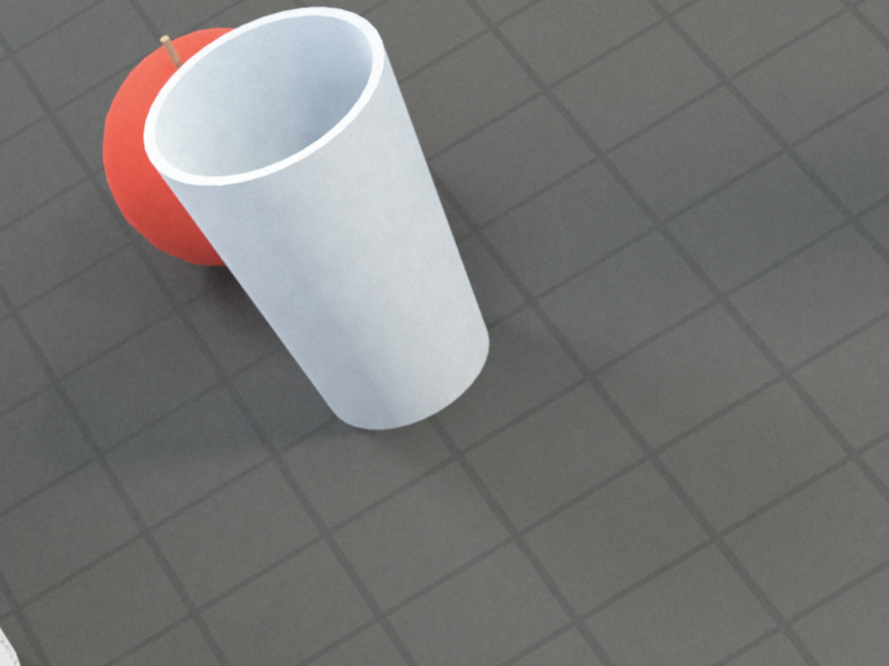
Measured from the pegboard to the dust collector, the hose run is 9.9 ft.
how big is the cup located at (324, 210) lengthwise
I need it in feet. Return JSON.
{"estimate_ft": 0.4}

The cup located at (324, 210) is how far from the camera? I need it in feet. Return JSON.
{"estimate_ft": 4.1}

